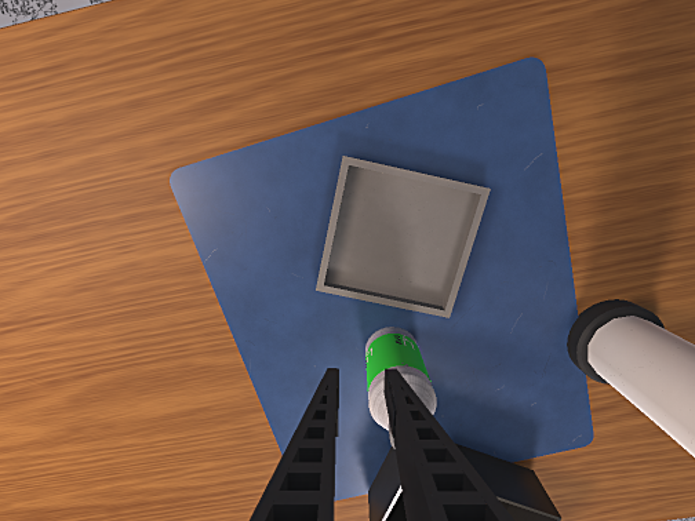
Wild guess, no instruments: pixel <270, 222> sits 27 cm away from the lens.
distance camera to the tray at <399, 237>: 34.7 cm
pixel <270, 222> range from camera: 34.8 cm
